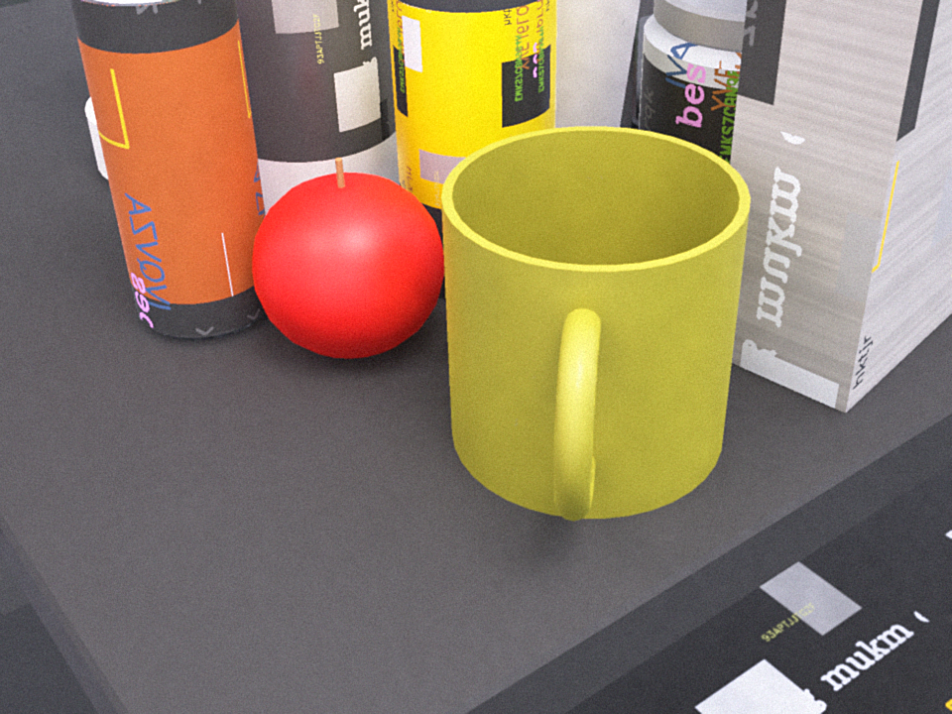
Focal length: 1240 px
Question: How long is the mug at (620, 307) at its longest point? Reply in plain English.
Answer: Approximately 12.5 cm.

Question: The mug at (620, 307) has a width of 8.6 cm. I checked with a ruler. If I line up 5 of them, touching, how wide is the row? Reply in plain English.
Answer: Going by the figure you gave, it's 43 cm.

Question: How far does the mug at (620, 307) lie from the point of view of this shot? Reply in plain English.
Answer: 33.6 cm from the camera.

